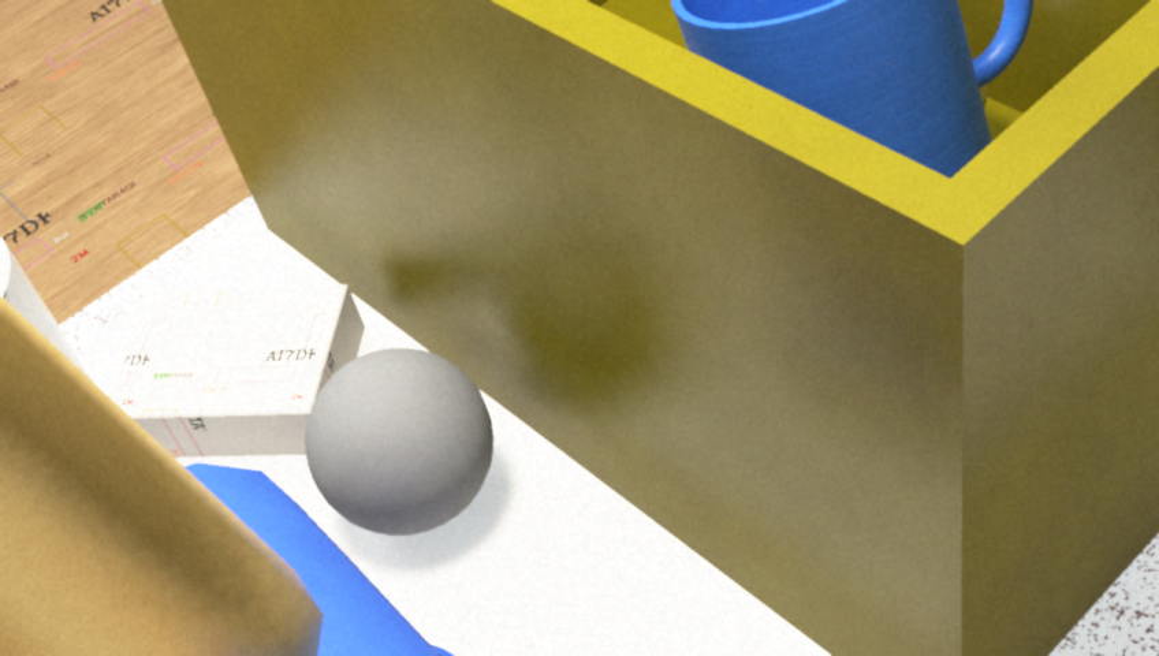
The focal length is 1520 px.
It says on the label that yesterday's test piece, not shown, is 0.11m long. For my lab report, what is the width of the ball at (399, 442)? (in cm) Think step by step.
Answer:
Distance from the camera ≈ 52.6 cm
Edge pixels: (305, 441), (492, 441)
Size in pixels = 492 − 305 = 187 px
True size = distance from the camera × size in pixels / focal length = 52.6 × 187 / 1520 = 6.5 cm
